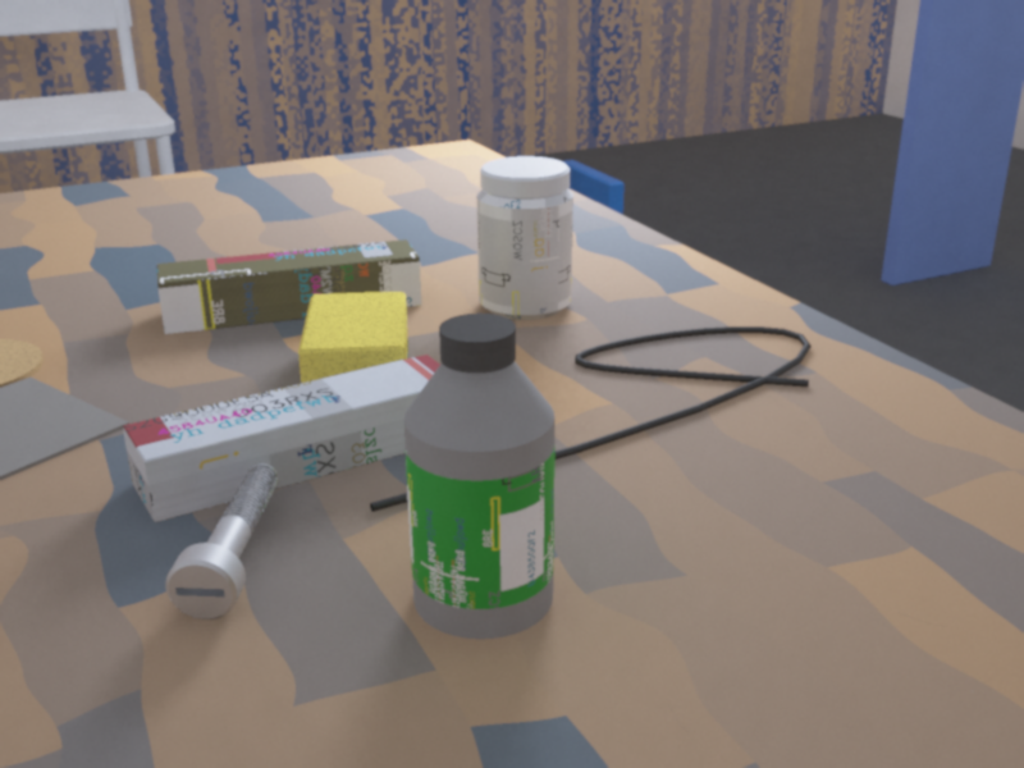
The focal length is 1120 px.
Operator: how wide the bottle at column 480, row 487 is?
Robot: 0.058 metres
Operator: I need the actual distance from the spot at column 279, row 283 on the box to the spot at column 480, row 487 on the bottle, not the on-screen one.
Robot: Looks like 0.389 metres.
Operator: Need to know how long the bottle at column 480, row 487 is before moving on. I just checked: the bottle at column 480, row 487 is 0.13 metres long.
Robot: It's 0.13 metres long.
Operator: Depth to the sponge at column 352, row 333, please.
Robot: It's 0.65 metres away.
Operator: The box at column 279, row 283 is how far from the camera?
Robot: That's 0.753 metres.
